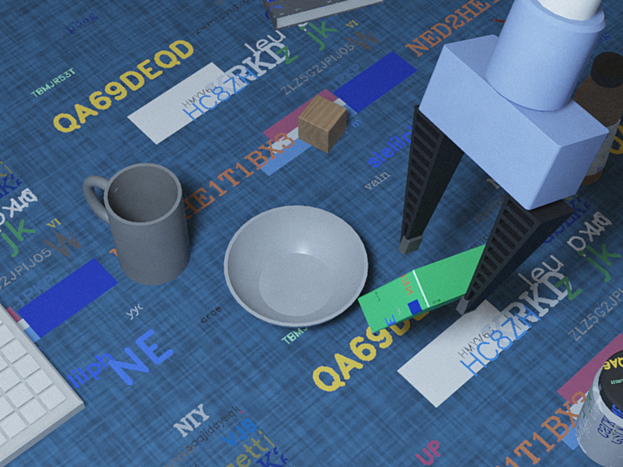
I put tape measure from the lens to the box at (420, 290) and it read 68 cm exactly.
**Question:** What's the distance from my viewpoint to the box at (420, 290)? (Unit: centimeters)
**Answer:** 68

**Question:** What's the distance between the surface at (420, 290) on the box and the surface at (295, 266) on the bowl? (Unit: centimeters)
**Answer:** 17.3

